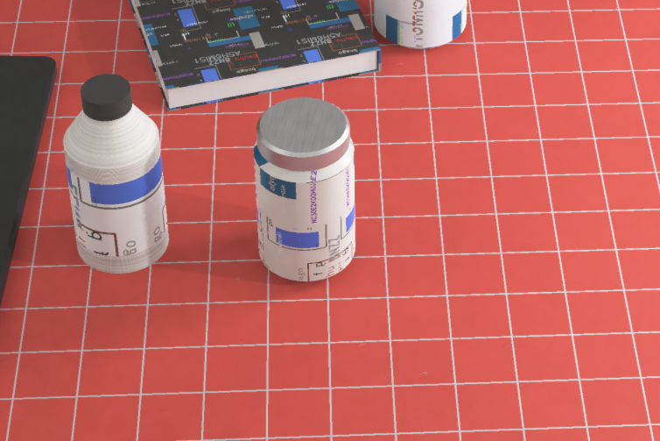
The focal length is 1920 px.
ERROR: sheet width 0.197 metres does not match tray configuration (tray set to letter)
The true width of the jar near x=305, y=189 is 0.06 metres.
